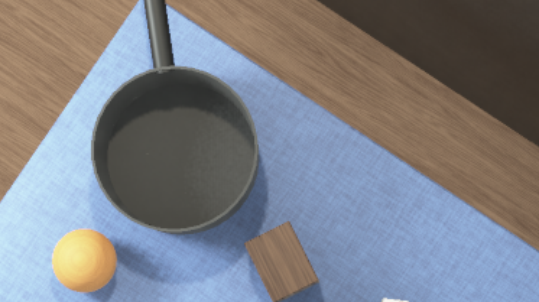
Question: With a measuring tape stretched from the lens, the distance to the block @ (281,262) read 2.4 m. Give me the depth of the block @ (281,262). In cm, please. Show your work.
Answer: Distance = 240.0 cm (as stated)
Answer: 240.0 cm
